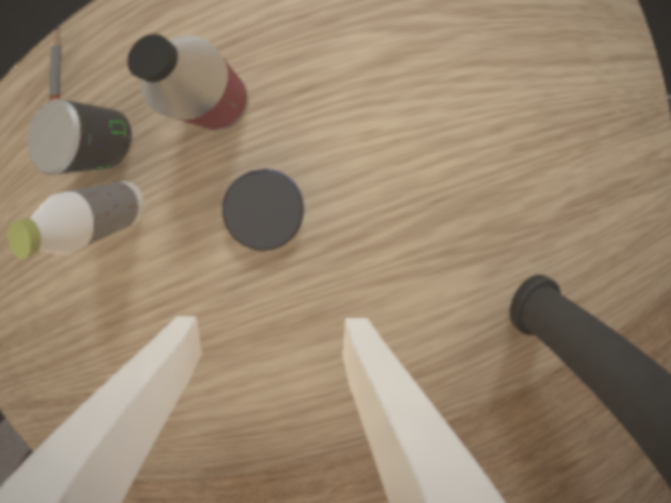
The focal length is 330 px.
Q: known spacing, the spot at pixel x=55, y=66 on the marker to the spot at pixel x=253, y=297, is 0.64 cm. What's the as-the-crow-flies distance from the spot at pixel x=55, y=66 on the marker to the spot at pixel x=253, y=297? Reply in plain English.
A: 0.64 cm can't be right. It looks like about 41 cm.
